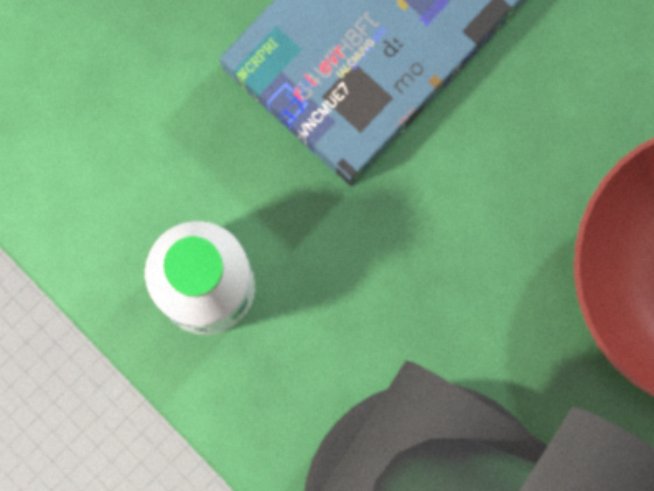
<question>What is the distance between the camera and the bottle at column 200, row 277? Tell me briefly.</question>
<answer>Around 1278 millimetres.</answer>
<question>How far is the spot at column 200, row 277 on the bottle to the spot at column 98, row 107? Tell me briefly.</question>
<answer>About 169 millimetres.</answer>
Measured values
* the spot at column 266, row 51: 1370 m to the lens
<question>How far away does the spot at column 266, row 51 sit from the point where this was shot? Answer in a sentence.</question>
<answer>It looks closer to 1370 millimetres, so I'd double-check that 1370 m.</answer>
